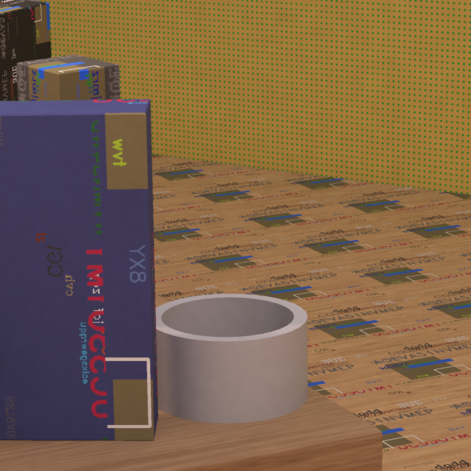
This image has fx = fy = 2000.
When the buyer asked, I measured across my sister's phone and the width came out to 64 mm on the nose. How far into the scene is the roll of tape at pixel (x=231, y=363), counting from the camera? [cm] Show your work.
Physical size ≈ 8.5 cm
Edge pixels: (157, 359), (307, 356)
Apparent size = √((307 - 157)² + (359 - 356)²) = 150 px
Depth = focal length · physical size / apparent size = 2000 · 8.5 / 150 = 113.3 cm
